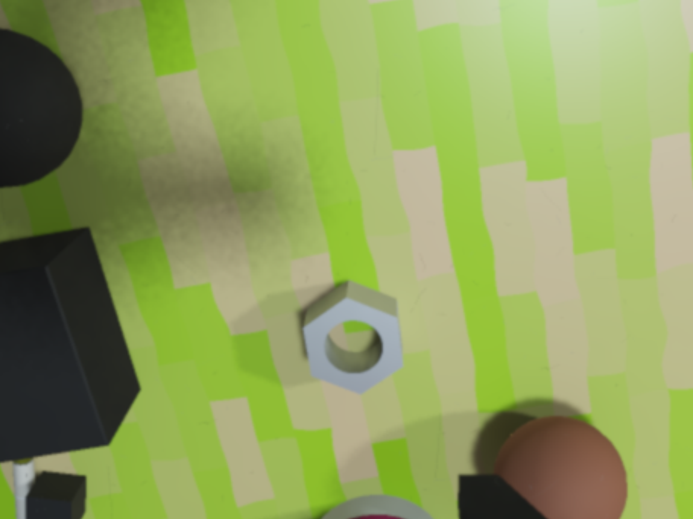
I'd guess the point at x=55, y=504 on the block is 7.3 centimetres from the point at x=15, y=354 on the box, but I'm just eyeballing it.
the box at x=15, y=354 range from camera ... 32.7 centimetres
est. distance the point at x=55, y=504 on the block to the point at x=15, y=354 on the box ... 9.2 centimetres
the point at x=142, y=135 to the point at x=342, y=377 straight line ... 12.7 centimetres
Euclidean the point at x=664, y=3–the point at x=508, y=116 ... 7.2 centimetres
